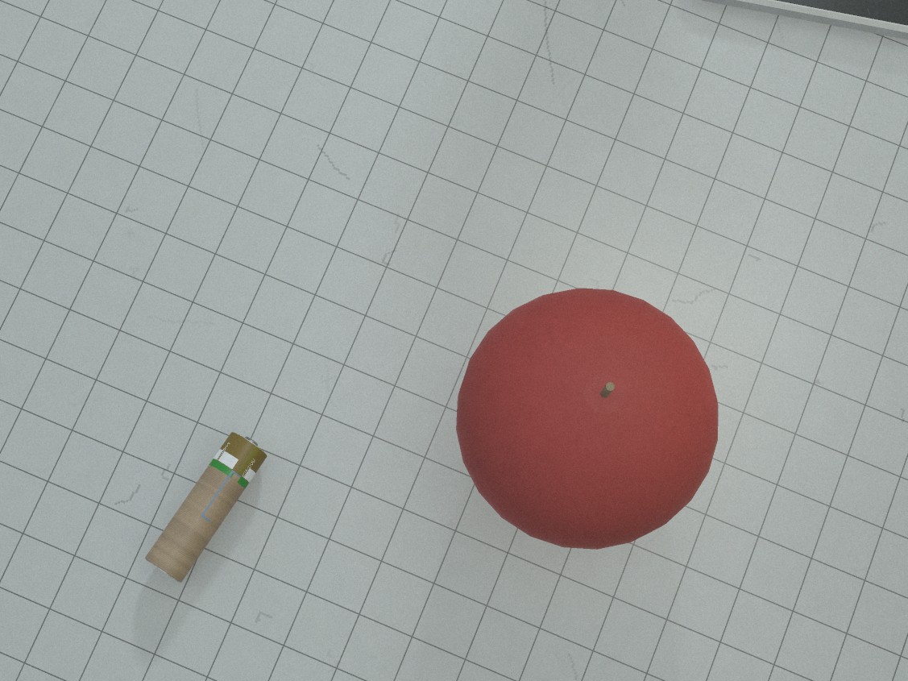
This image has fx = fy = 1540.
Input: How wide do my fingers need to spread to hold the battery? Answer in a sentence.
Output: Edge to edge, the battery spans 14 millimetres.
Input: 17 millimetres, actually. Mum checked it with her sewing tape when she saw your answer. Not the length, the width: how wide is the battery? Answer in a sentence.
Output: For the battery, the width is 17 millimetres.
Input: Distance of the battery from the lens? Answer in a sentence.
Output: The battery is at a depth of 610 millimetres.
